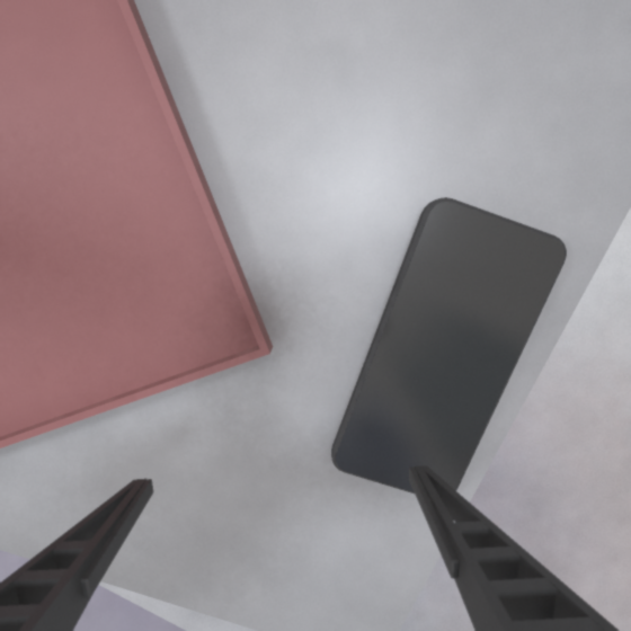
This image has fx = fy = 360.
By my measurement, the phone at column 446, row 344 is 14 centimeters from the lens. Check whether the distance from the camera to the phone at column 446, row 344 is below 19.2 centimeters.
Yes
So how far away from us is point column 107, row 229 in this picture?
13.6 centimeters from the camera.
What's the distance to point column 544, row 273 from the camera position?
13.4 centimeters from the camera.
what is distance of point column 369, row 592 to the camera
Depth: 17.2 centimeters.
